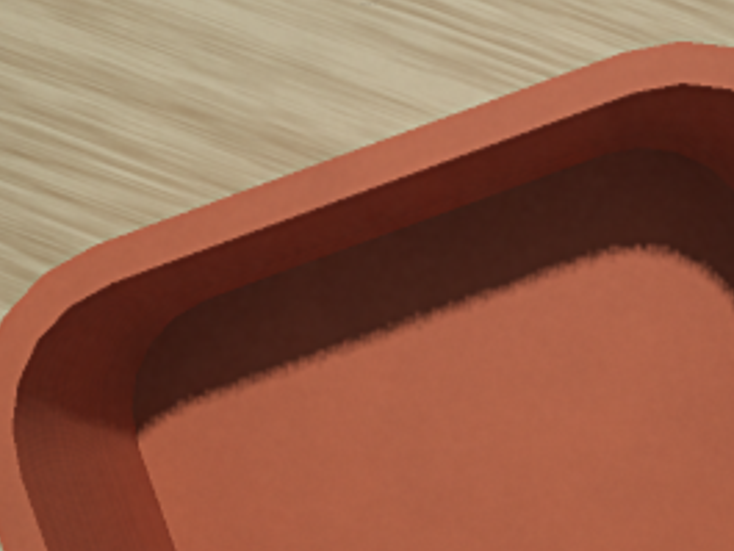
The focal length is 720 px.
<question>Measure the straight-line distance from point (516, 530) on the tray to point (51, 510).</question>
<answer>They're about 10 cm apart.</answer>
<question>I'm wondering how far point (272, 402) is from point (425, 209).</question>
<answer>~6 cm</answer>
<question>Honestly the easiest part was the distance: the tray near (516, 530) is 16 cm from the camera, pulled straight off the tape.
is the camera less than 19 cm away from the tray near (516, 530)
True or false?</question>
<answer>true</answer>
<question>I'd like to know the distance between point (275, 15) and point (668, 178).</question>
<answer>10 cm</answer>
